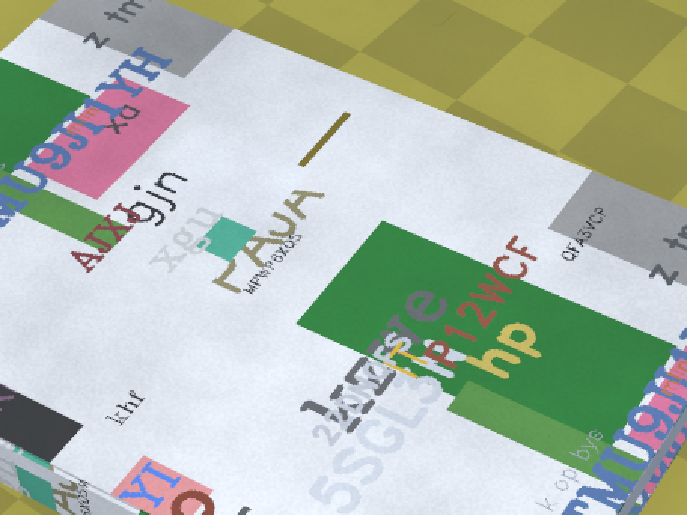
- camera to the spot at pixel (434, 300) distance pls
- 18.2 in
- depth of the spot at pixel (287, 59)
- 20.5 in
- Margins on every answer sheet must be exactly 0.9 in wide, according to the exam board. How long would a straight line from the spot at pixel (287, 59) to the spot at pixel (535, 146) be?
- 2.7 in
